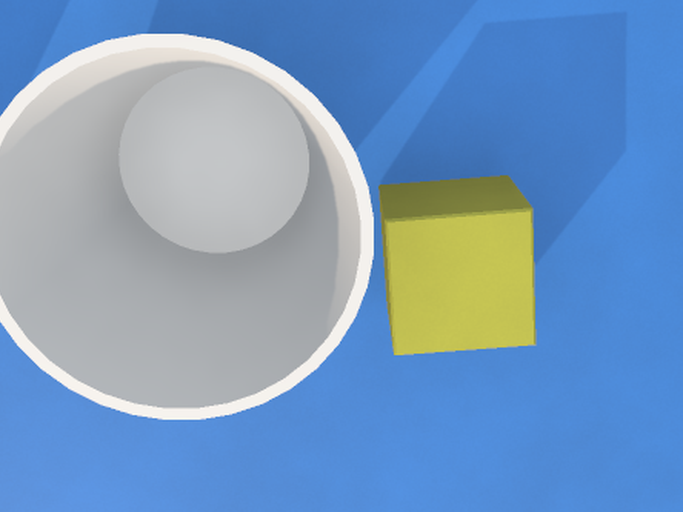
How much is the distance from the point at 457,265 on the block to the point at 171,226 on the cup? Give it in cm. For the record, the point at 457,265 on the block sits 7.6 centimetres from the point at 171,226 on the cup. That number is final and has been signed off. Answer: 7.6 centimetres
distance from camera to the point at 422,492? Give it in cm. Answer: approximately 27.6 centimetres
